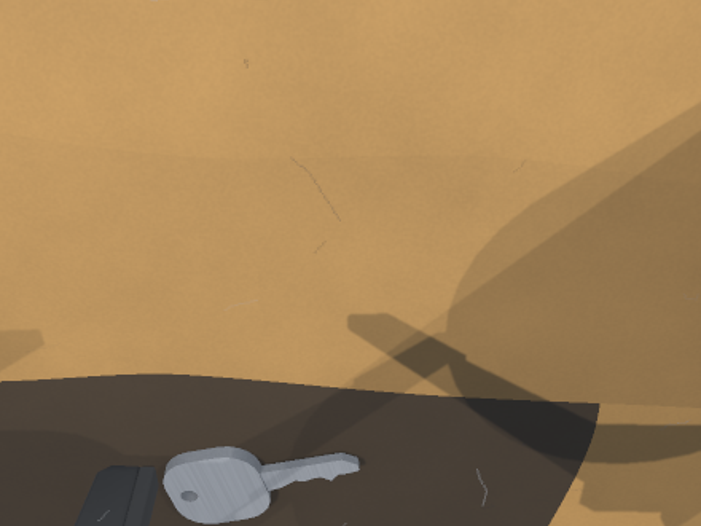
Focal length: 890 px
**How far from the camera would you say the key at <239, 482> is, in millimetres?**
204 mm

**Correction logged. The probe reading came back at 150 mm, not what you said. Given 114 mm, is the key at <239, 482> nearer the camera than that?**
no

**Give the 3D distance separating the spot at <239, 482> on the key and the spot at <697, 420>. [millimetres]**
75 mm

